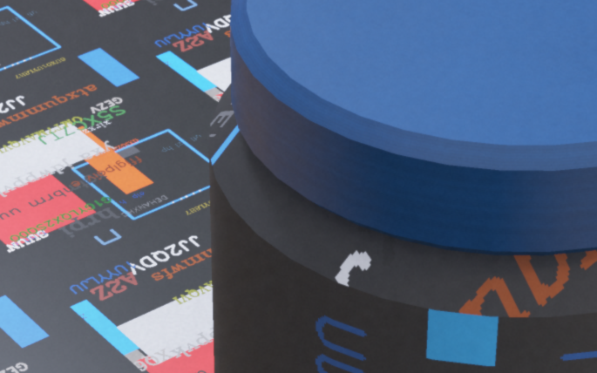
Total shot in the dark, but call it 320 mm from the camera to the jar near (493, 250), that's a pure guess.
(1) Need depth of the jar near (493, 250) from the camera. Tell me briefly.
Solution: Maybe 257 mm.
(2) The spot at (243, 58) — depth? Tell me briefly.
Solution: Roughly 270 mm.
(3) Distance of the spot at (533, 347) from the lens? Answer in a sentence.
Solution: It's 261 mm away.
